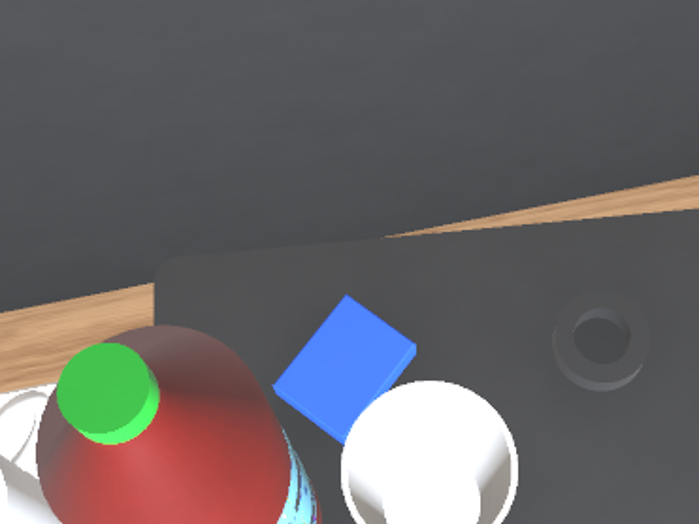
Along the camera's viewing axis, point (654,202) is 60 inches out.
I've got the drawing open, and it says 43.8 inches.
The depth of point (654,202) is 43.8 inches.
